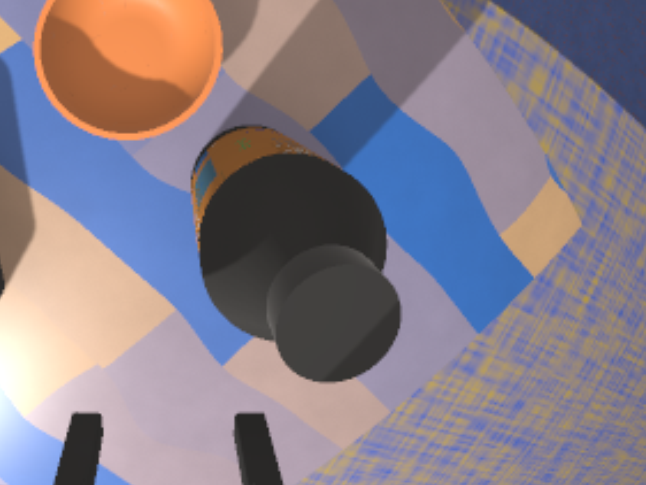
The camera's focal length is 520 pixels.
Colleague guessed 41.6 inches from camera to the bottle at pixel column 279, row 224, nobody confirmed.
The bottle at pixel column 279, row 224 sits 5.3 inches from the camera.
